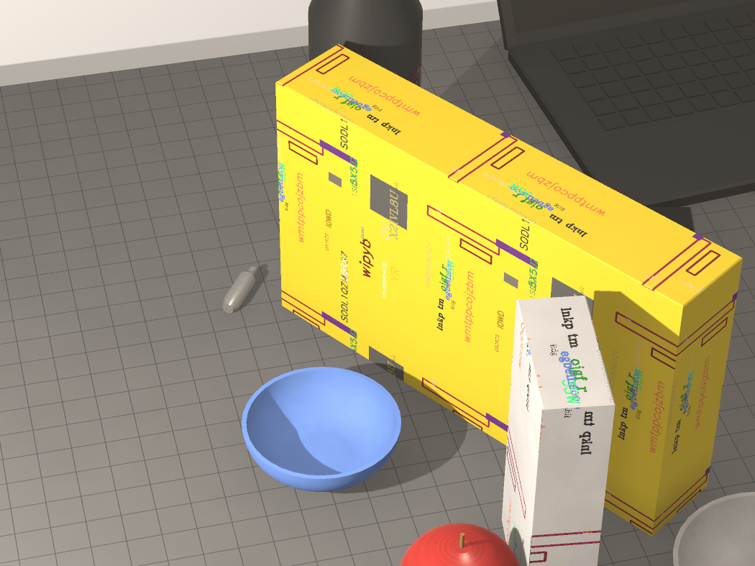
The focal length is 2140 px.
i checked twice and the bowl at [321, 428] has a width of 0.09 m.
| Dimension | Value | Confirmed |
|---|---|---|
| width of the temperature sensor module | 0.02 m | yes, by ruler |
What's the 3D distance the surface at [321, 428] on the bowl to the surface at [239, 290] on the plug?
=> 0.13 m.
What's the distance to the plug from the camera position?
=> 1.33 m.
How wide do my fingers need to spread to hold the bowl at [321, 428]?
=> 0.09 m.
